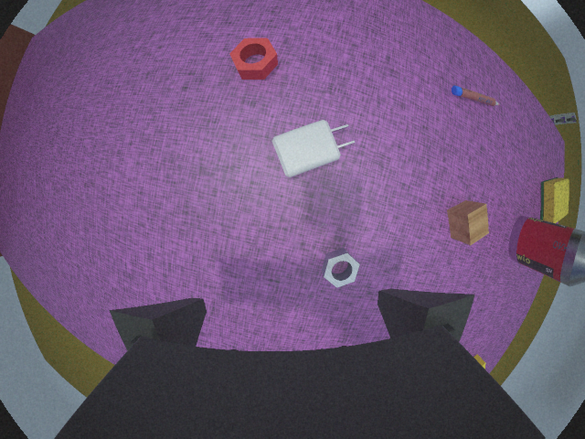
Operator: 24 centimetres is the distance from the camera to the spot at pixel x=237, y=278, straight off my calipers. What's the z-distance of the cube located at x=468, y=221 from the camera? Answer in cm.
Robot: 19.2
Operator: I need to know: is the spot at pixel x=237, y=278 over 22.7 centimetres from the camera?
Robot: yes
